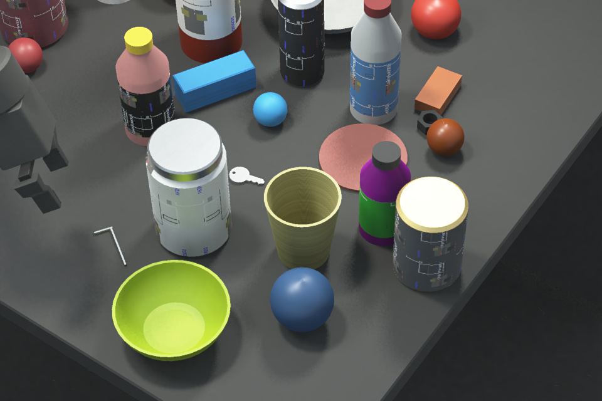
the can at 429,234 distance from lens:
1.5 metres
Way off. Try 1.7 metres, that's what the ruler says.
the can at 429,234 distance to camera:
1.7 metres
